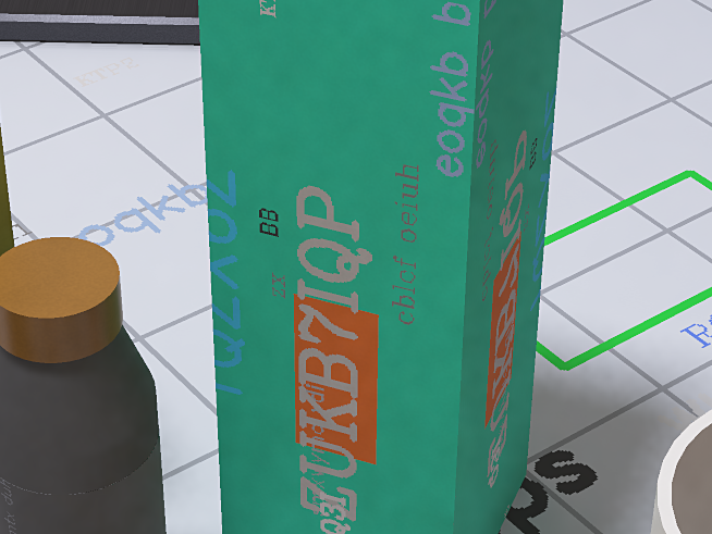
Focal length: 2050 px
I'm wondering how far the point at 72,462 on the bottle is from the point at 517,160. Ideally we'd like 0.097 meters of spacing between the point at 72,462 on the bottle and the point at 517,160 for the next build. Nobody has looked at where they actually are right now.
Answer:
0.125 meters
